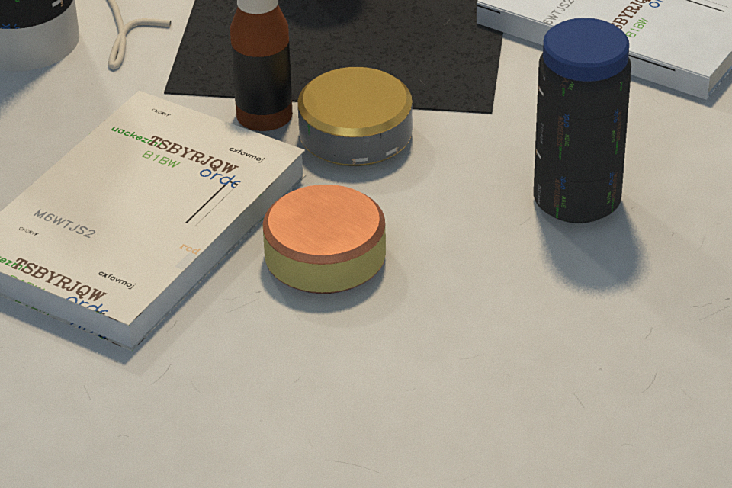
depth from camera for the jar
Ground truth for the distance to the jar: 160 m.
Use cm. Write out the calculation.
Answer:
160 m can't be right, so I'll go by the picture.
True size ≈ 6.3 cm
Edges: (536, 118), (627, 122)
Size in the image = √((627 - 536)² + (122 - 118)²) = 91 px
Focal length ≈ 2140 px
Distance from the camera = focal length · true size / size in the image = 2140 · 6.3 / 91 = 148.2 cm
